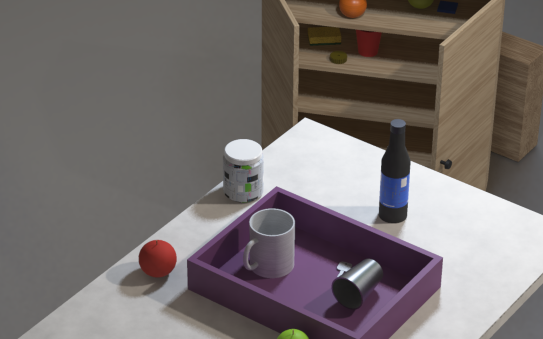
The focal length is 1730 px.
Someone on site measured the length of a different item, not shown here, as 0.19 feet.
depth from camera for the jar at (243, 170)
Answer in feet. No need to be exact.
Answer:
12 feet
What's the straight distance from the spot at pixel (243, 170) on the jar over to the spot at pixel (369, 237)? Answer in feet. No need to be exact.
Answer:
1 foot
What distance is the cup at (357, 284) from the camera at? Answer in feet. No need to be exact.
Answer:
11 feet
